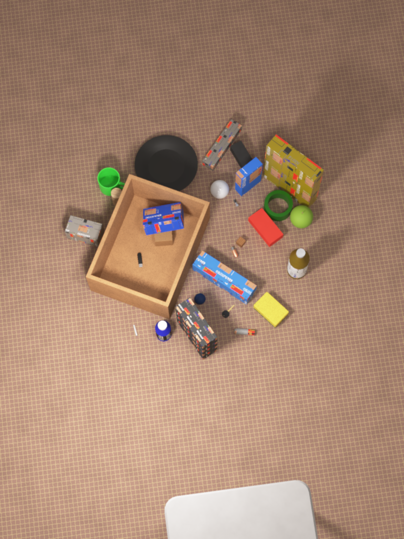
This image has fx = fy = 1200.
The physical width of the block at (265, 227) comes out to 0.2ft.
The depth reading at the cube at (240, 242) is 14ft.
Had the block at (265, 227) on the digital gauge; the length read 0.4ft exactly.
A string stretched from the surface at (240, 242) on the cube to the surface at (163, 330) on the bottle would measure 1.4ft.
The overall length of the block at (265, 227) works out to 0.4ft.
